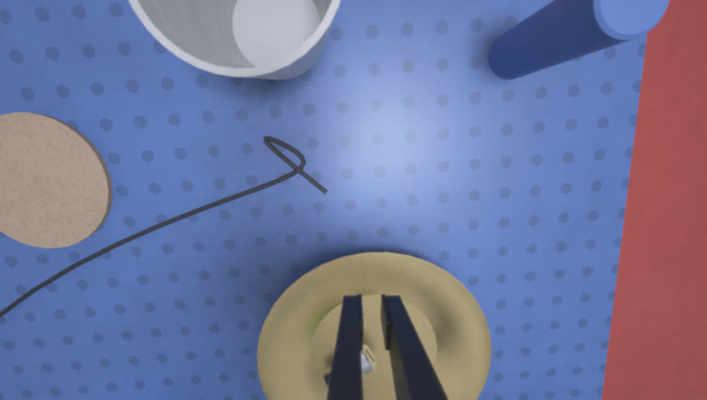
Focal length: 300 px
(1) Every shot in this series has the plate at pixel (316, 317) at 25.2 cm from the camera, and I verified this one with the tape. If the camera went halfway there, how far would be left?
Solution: 12.6 cm.
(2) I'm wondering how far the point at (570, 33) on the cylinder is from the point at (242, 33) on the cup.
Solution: About 19.7 cm.
